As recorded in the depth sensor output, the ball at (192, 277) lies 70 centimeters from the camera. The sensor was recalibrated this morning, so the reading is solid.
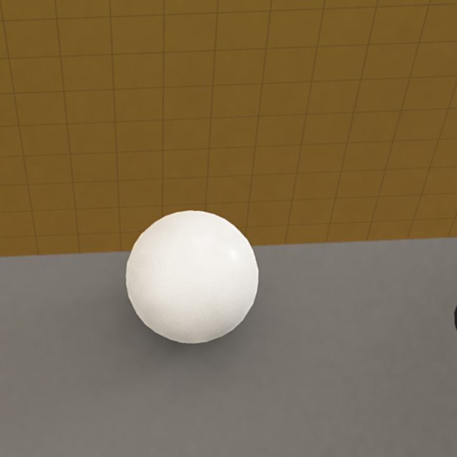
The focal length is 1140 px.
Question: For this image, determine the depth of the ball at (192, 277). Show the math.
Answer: Distance from the camera ≈ 70.0 cm, as given
Answer: 70.0 cm
